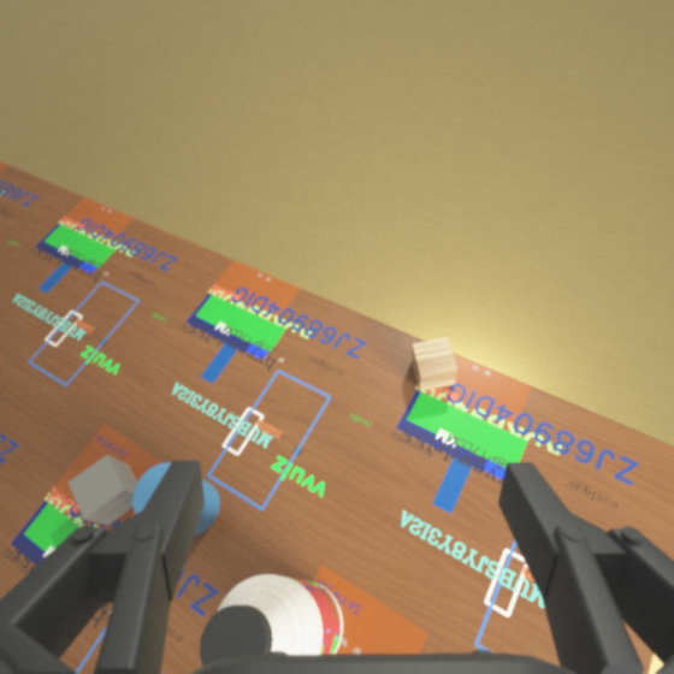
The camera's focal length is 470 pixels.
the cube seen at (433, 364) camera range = 414 millimetres
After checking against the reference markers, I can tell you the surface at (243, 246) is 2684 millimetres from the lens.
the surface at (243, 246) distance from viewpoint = 2684 millimetres
